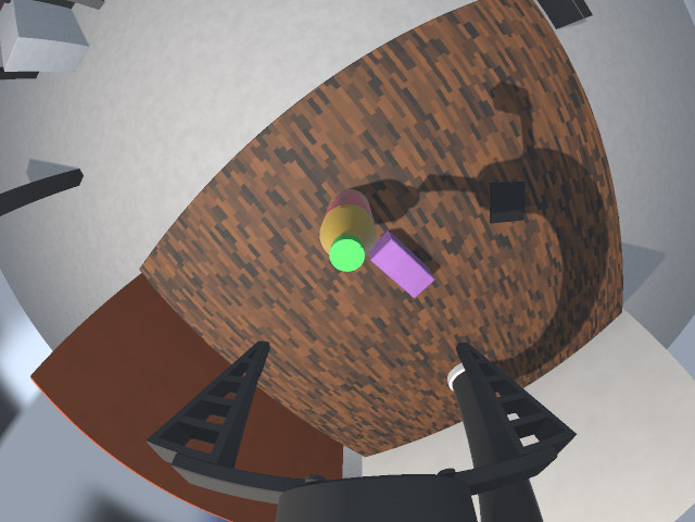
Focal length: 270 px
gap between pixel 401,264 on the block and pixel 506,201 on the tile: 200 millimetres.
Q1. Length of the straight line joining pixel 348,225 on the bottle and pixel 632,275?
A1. About 2635 millimetres

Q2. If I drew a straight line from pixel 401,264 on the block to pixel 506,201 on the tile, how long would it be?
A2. 200 millimetres

